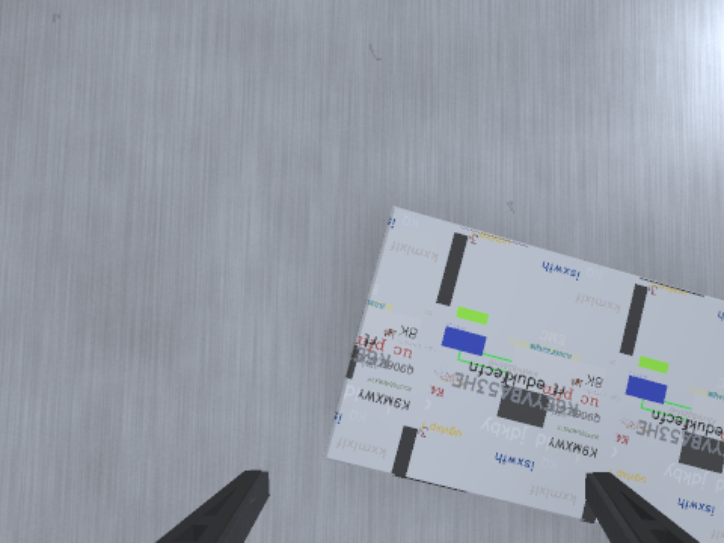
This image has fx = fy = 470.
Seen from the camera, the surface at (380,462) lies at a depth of 12.2 cm.
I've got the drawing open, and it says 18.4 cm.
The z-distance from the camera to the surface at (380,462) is 18.4 cm.
